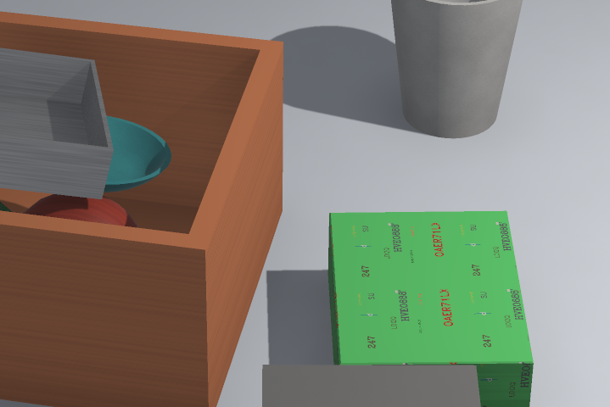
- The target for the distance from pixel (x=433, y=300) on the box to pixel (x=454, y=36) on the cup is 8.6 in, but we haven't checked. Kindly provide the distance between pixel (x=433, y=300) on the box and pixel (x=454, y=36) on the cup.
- 8.5 in
